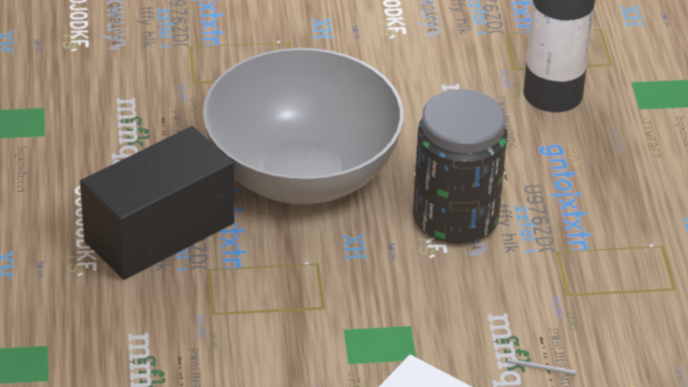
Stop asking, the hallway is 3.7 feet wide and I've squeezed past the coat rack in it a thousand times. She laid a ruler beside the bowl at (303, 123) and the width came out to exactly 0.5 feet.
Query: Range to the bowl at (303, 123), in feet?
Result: Approximately 6.2 feet.
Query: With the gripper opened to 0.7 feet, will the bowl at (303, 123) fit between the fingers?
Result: Yep.
